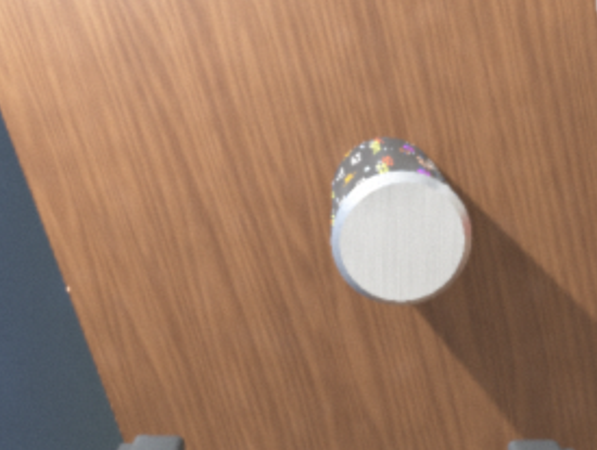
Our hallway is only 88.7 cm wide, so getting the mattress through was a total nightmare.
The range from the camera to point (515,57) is 44.2 cm.
